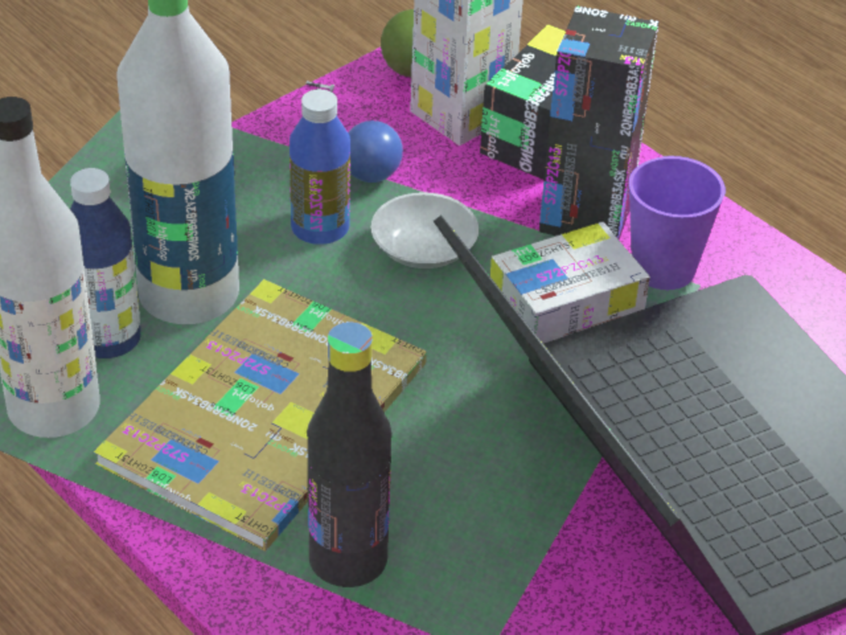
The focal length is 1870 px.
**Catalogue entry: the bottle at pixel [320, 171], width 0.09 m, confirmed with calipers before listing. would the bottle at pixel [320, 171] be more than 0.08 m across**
Yes

